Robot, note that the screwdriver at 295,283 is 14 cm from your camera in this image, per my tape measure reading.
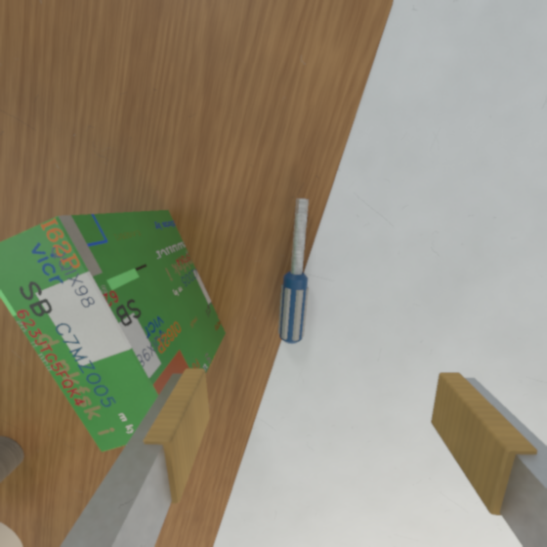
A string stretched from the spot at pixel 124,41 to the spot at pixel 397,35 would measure 12.7 cm.
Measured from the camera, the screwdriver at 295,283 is 14 cm away.
